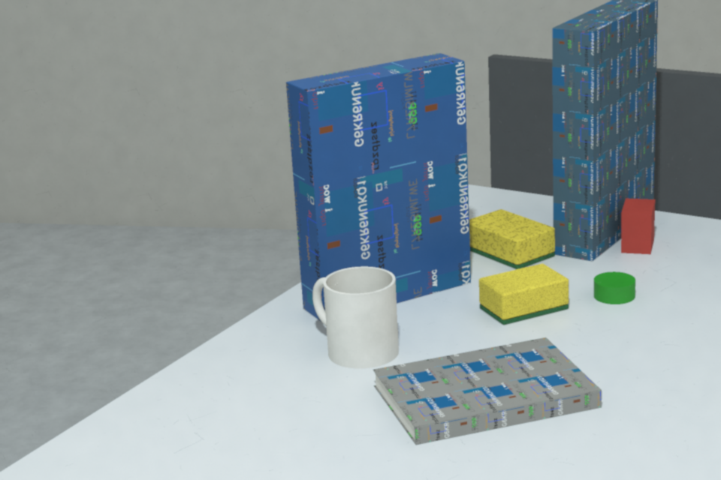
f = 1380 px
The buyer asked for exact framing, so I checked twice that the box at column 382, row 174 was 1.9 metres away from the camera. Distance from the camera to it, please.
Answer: 1.9 metres.
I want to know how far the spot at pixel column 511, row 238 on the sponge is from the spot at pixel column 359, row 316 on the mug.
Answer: 0.39 metres.
